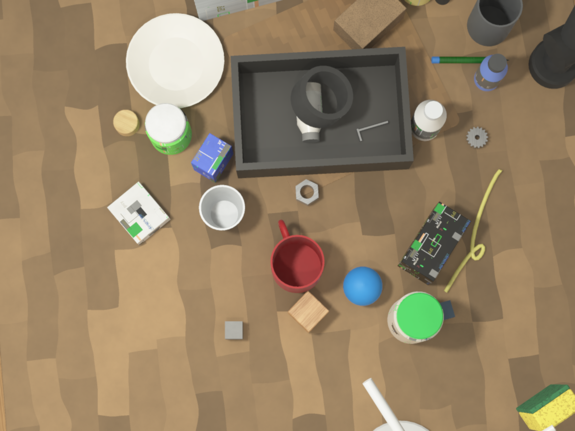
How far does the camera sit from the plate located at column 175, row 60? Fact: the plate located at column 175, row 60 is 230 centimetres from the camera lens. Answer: 230 centimetres
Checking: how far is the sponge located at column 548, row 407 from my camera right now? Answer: Around 160 centimetres
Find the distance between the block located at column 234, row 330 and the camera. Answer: Around 219 centimetres
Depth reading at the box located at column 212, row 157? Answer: Around 219 centimetres
